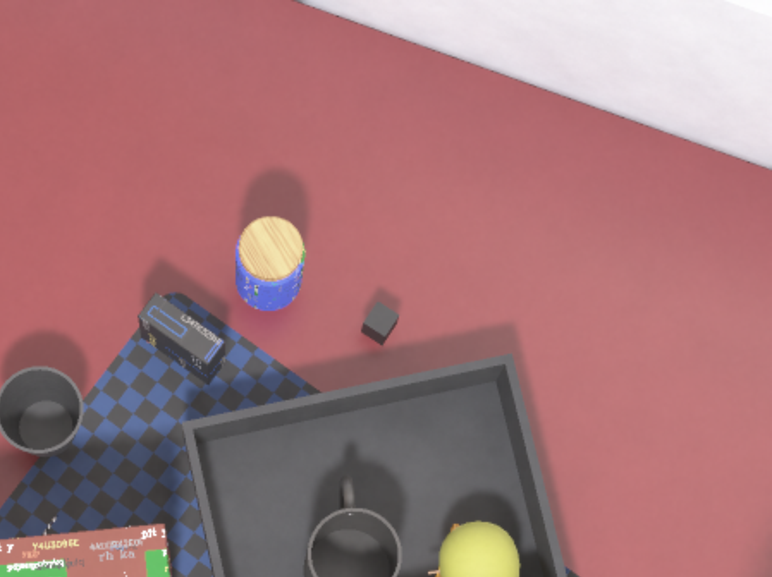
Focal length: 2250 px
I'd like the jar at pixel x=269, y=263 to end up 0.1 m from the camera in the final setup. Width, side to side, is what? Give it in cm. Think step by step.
Depth ≈ 198.1 cm
Opposite edges: (236, 263), (303, 263)
Apparent size = 303 − 236 = 67 px
Real size = depth × apparent size ÷ focal length = 198.1 × 67 ÷ 2250 = 5.9 cm
